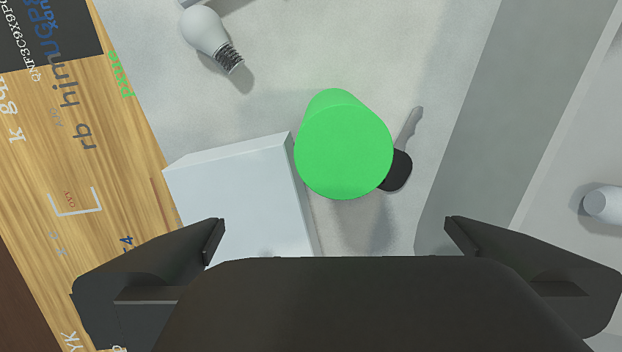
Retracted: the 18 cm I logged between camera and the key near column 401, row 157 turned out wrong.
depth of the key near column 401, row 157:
19 cm
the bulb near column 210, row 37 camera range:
15 cm
